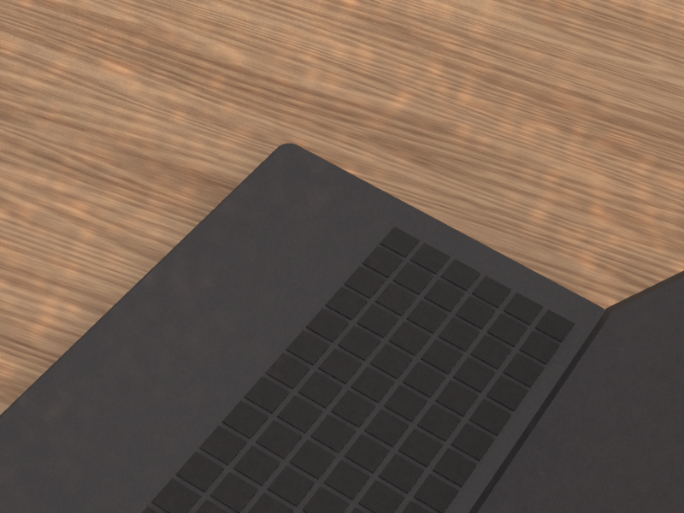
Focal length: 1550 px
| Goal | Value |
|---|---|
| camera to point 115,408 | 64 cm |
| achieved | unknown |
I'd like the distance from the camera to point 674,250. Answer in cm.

88.3 cm

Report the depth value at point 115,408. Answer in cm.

72.9 cm

